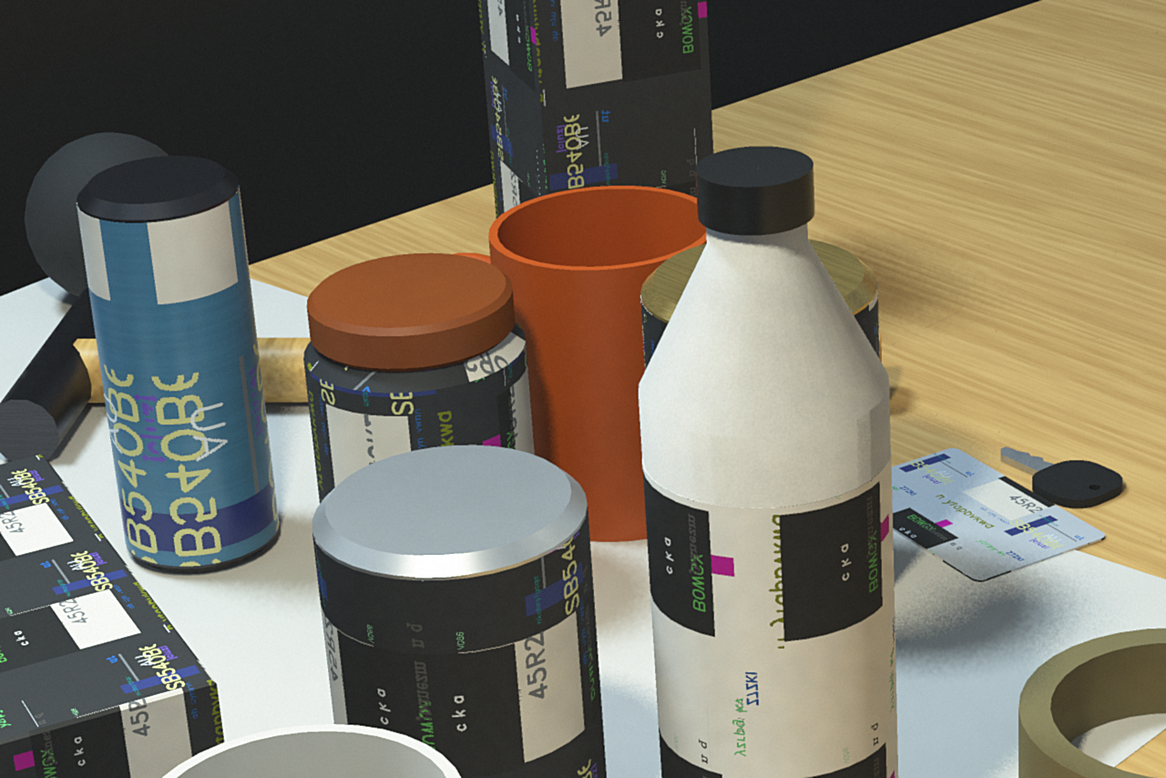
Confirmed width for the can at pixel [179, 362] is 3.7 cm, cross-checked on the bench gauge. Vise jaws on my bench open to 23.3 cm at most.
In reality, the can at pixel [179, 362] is 3.7 cm wide.
